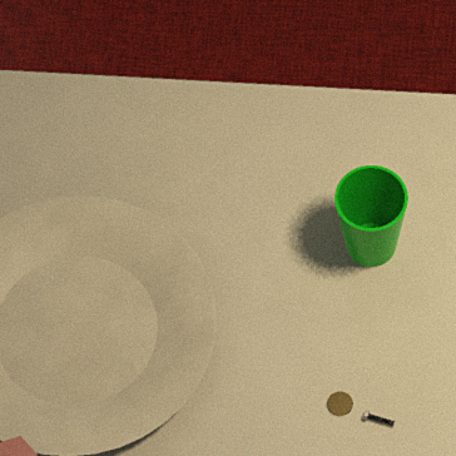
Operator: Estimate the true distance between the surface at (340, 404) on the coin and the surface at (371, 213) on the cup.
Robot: Approximately 0.18 m.
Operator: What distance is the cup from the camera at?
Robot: Approximately 2.43 m.
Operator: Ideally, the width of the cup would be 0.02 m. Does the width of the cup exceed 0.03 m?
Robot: Yes.
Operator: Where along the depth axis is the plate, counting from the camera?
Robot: Approximately 2.41 m.
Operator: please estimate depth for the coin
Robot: Approximately 2.37 m.
